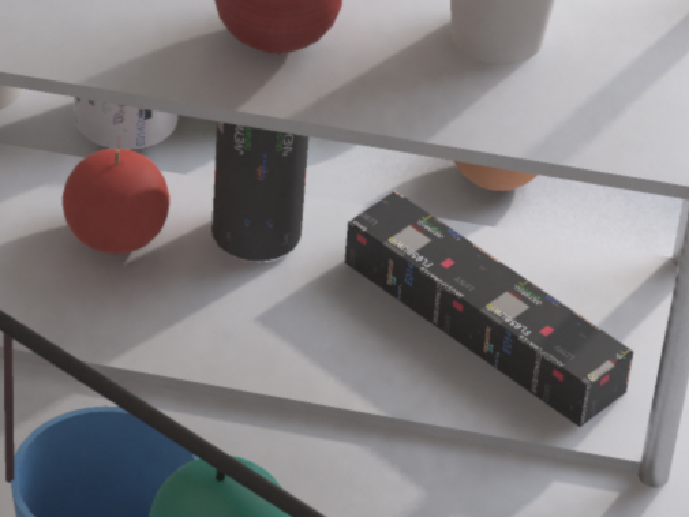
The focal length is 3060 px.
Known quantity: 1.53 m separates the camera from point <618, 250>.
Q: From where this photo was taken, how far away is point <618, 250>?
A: 1.53 m
